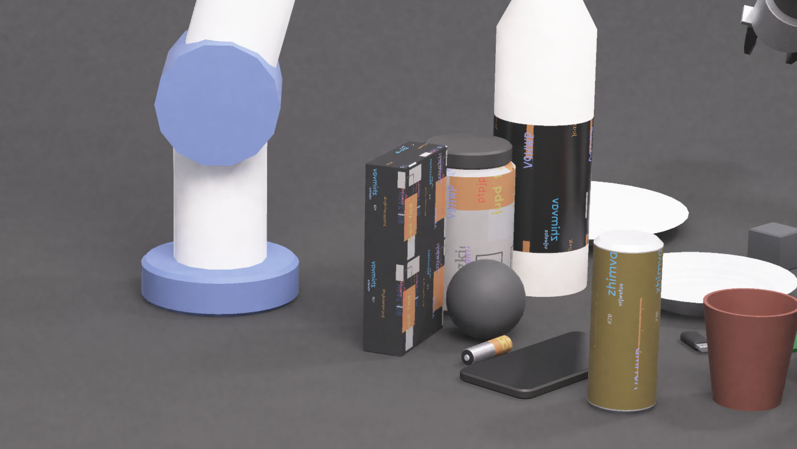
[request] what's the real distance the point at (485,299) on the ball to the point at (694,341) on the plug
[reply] ~0.18 meters
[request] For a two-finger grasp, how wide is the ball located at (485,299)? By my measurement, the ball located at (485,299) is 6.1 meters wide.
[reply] 6.1 meters can't be right. It looks like about 0.07 meters.
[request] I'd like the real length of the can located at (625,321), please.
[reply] ~0.14 meters
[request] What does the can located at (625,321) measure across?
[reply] ~0.05 meters
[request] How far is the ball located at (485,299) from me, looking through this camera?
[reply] ~2.02 meters
